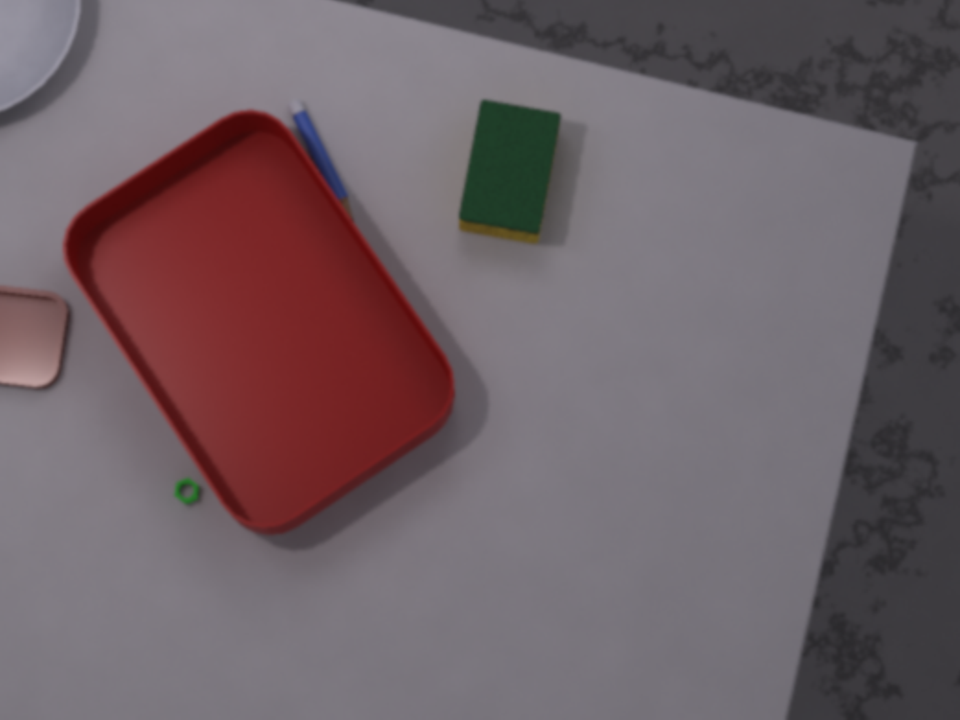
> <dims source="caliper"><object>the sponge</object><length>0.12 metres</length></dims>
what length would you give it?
0.12 metres
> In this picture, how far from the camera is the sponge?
2.04 metres
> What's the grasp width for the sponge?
0.07 metres
